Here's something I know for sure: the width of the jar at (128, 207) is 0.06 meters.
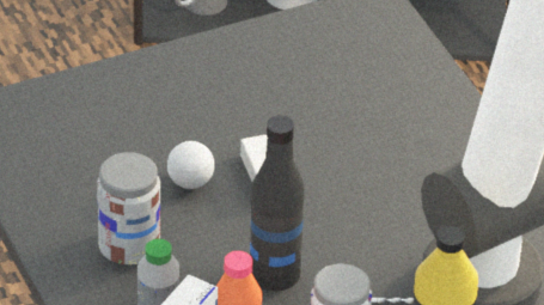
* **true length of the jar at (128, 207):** 0.11 meters.
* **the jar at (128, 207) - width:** 0.06 meters.
